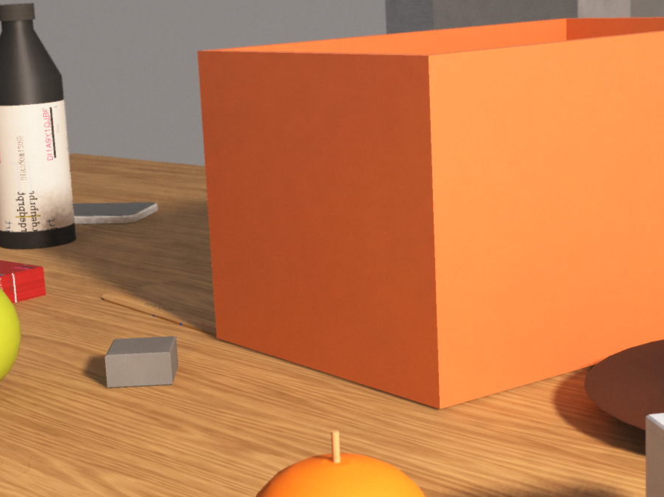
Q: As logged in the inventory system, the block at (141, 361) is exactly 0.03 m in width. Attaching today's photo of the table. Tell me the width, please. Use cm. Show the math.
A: Actual size = 3.0 cm, as given
So the width is 3.0 cm.
